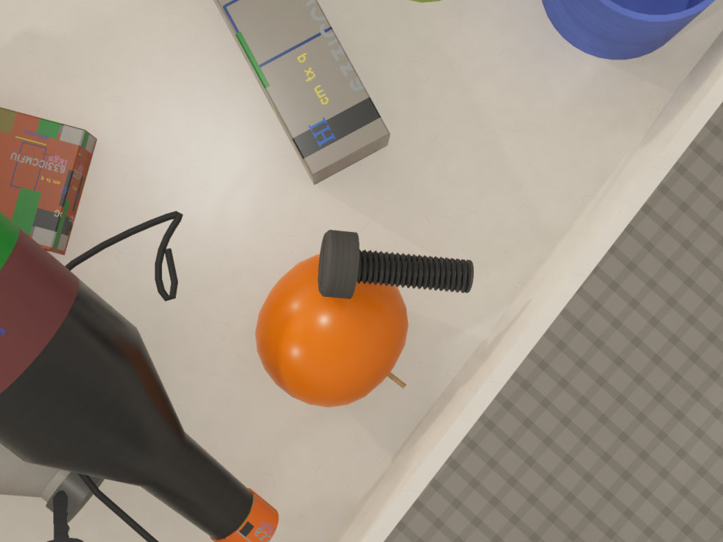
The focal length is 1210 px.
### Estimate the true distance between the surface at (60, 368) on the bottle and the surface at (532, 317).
The distance is about 19.9 cm.

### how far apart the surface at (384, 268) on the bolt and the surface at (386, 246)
About 8.6 cm.

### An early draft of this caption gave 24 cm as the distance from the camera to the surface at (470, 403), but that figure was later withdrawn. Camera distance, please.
Estimated at 51.1 cm.

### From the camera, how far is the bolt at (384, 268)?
The bolt at (384, 268) sits about 54.6 cm away.

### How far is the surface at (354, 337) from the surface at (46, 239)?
Roughly 16.5 cm in a straight line.

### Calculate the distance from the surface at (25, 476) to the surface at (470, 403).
About 21.6 cm.

